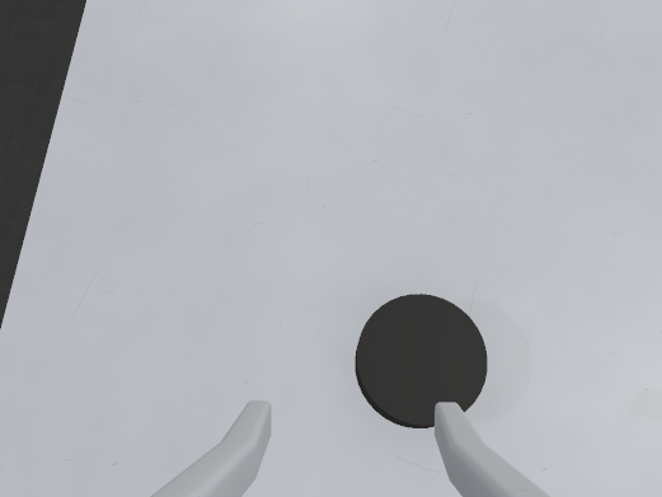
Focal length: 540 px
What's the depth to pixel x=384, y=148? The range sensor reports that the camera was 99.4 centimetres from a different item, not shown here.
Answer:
28.1 centimetres.
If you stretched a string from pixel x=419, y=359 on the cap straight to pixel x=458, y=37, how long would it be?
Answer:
19.2 centimetres.
